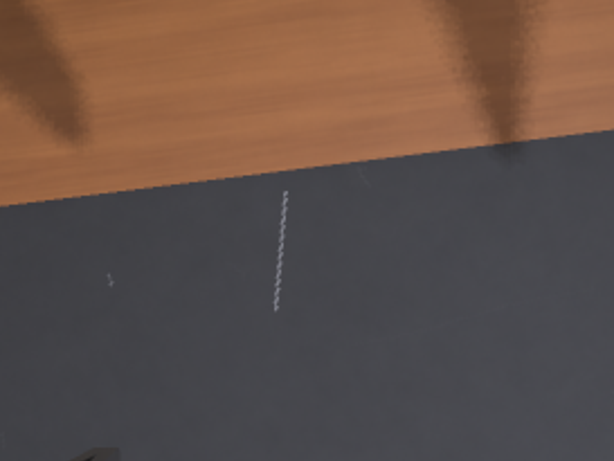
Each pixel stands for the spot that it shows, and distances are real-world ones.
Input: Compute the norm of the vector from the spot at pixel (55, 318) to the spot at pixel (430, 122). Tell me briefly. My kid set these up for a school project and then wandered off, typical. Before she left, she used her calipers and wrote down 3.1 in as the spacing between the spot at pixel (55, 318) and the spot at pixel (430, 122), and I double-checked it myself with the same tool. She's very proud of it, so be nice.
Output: I get 3.1 in.
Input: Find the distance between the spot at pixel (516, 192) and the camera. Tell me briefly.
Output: It's 5.9 in away.
